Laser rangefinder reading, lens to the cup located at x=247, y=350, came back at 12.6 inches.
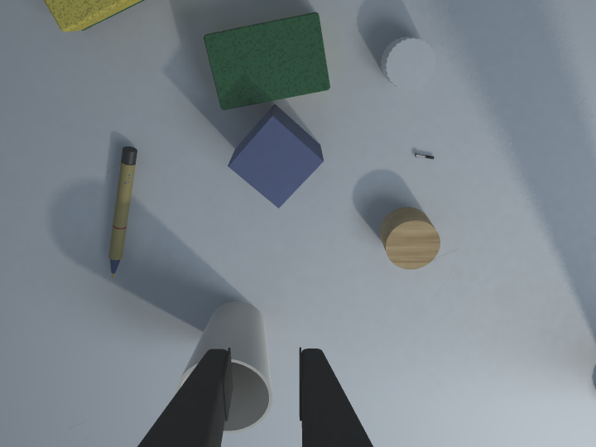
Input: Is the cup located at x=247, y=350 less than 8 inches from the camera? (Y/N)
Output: N
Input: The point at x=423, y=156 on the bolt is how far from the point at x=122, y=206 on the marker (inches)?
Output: About 8.3 inches
